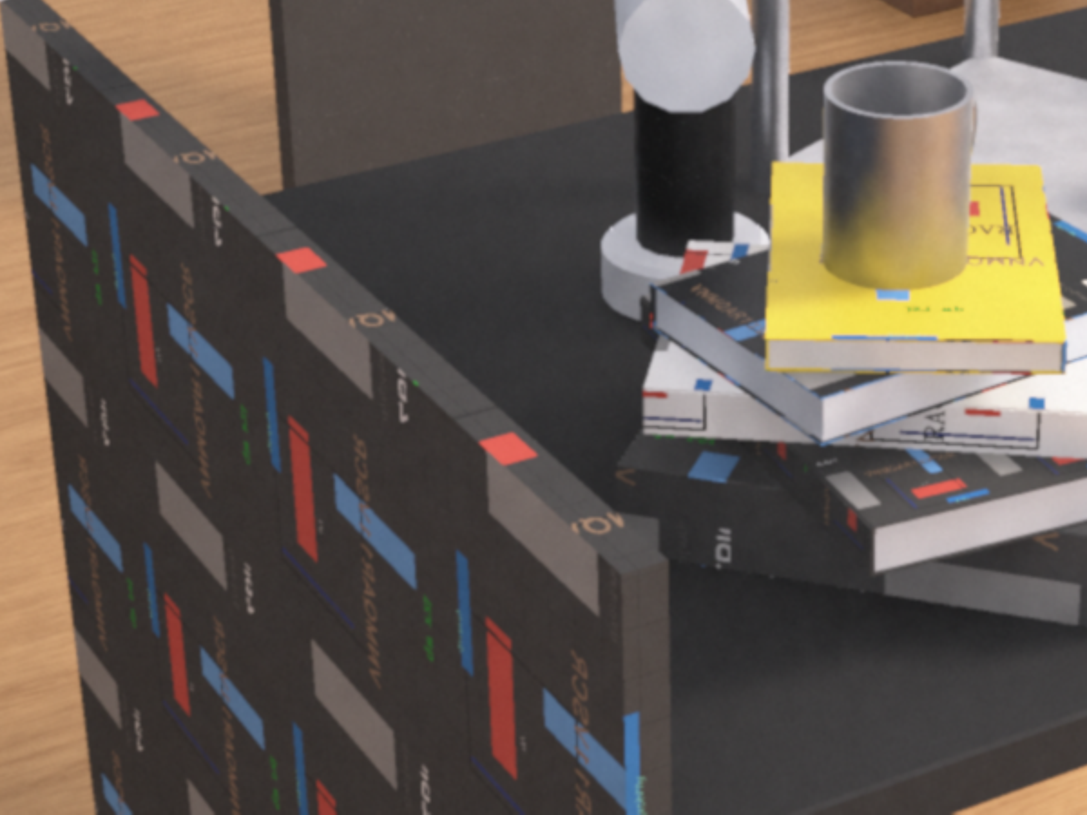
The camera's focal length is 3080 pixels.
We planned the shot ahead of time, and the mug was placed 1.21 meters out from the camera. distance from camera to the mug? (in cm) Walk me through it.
Depth ~ 121.0 cm (from the question)
So the depth is 121.0 cm.
